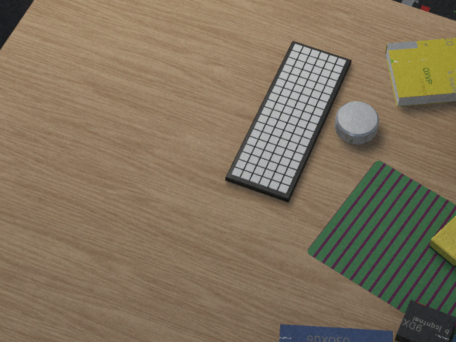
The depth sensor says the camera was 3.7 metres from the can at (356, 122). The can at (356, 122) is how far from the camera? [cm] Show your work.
Depth ≈ 370.0 cm, as given
No estimate is needed, so the answer is 370.0 cm.
